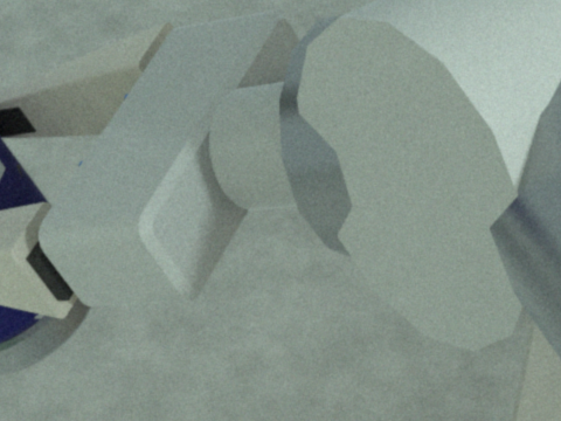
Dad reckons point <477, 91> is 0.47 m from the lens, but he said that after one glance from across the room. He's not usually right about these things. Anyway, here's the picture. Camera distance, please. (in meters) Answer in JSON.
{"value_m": 0.473}
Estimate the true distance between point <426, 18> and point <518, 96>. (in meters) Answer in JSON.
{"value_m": 0.034}
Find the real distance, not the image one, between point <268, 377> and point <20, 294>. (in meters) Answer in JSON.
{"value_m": 1.441}
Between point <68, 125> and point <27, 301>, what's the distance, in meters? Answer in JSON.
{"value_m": 0.099}
